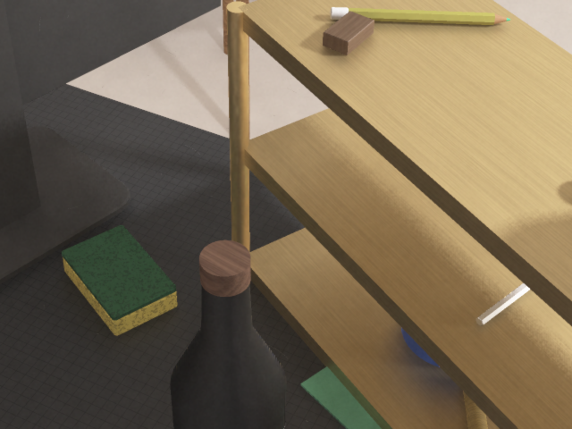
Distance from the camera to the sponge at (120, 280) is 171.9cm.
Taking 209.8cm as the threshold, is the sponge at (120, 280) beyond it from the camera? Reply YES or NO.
NO
